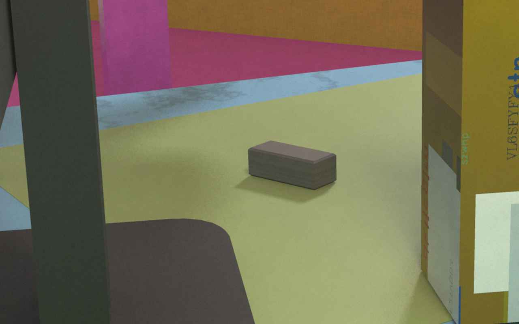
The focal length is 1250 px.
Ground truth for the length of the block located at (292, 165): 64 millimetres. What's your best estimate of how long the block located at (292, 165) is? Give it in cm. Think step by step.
Actual span = 6.4 cm, as given
There's nothing to calculate: the length is 6.4 cm.
